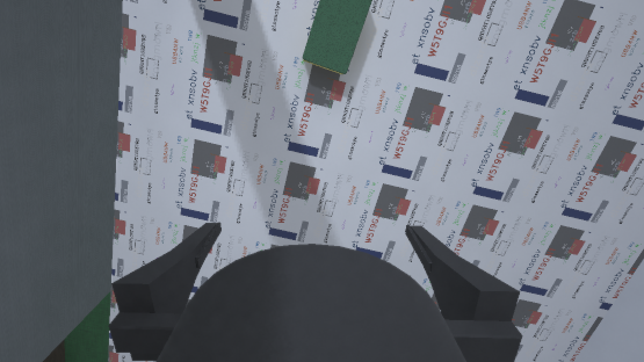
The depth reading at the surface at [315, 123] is 45.9 centimetres.
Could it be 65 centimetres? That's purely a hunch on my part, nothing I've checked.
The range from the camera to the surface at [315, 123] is 45.9 centimetres.
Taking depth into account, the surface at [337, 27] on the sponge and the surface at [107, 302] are 162.8 centimetres apart.
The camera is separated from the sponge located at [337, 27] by 38.6 centimetres.
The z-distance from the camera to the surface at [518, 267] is 55.3 centimetres.
